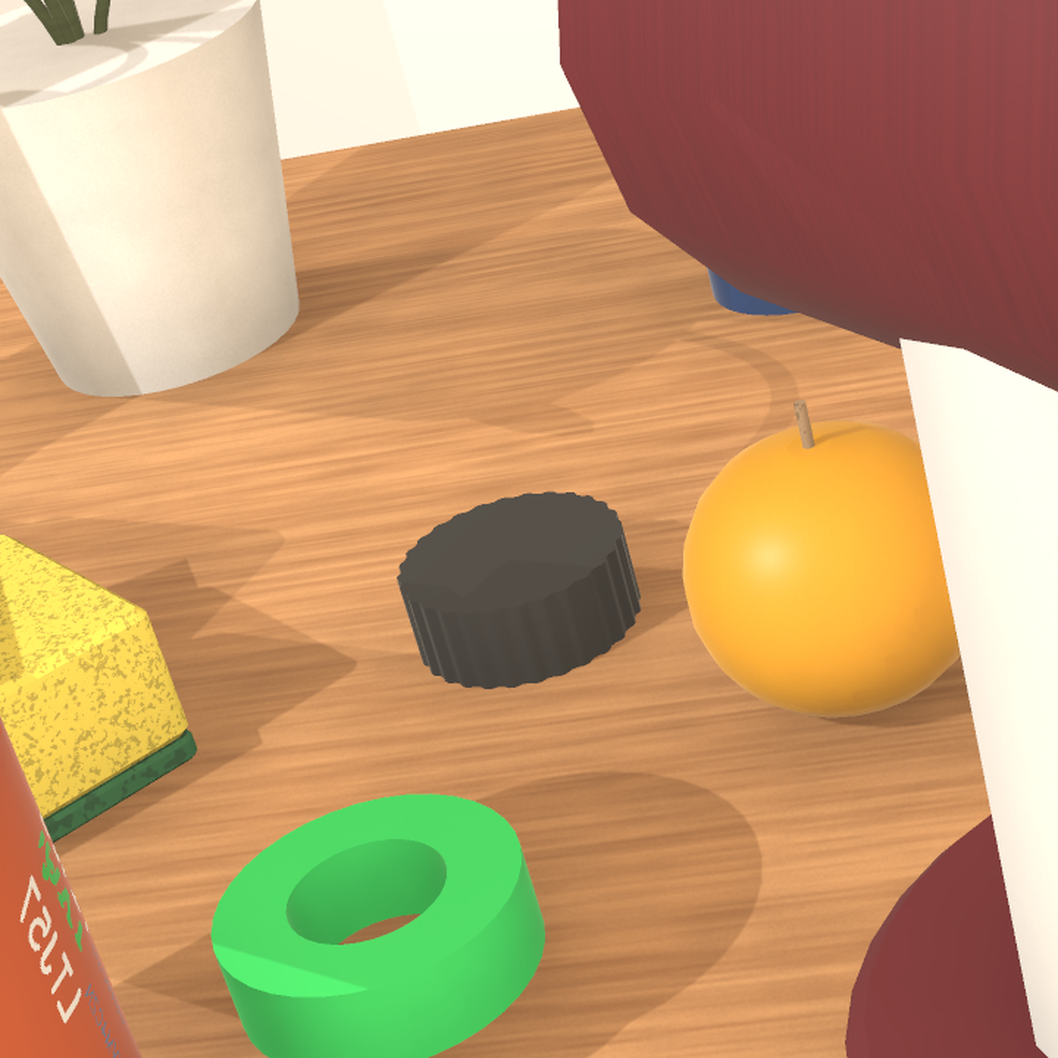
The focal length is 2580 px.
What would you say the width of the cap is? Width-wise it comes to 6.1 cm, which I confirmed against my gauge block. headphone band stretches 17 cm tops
6.1 cm
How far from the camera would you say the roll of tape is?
54.9 cm
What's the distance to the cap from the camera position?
67.6 cm
